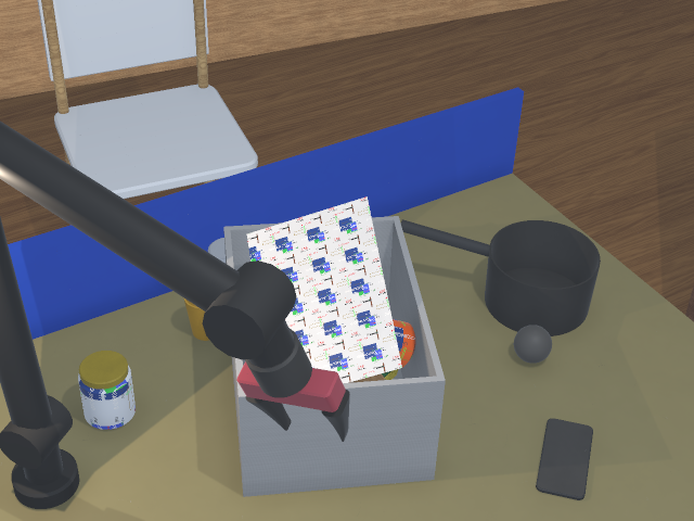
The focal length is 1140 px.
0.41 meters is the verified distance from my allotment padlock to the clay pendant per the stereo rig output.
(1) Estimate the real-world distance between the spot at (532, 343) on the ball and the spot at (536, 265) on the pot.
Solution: roughly 0.28 meters
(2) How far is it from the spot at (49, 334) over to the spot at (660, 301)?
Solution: Roughly 1.13 meters in a straight line.
